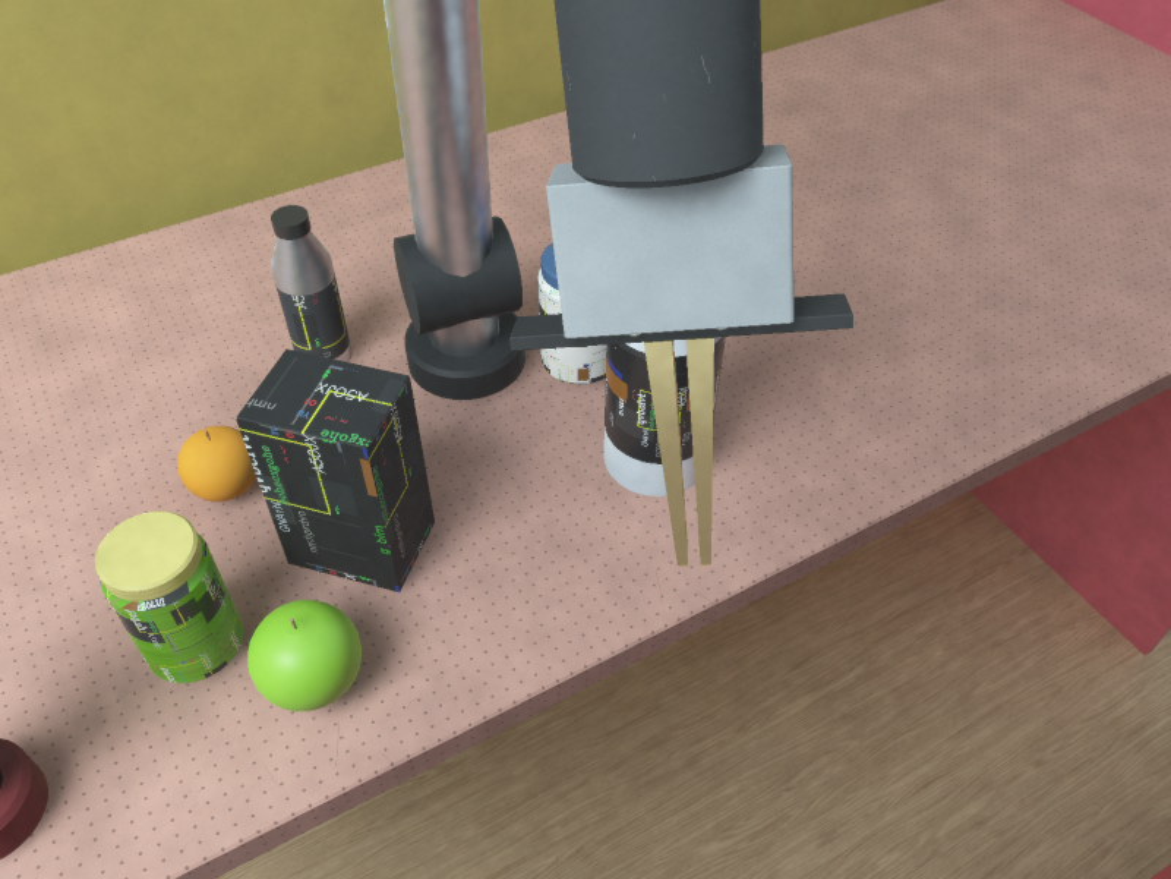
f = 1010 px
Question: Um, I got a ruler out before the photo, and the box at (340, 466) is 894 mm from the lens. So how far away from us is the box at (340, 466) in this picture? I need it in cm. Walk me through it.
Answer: Depth = 89.4 cm (given)
No estimate is needed, so the answer is 89.4 cm.
